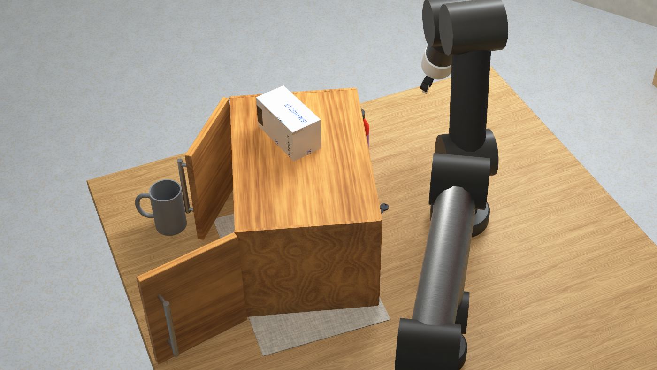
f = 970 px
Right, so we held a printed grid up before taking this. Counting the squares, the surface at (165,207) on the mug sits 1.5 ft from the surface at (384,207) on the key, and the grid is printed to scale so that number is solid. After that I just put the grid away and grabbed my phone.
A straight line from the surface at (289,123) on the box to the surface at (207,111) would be 5.9 ft long.
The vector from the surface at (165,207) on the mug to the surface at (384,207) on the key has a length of 1.5 ft.
